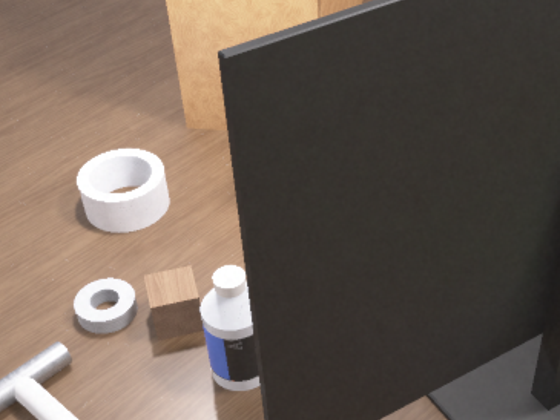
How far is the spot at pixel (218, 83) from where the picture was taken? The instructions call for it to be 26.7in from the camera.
47.4in, roughly.
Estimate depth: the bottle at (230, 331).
33.2in or so.
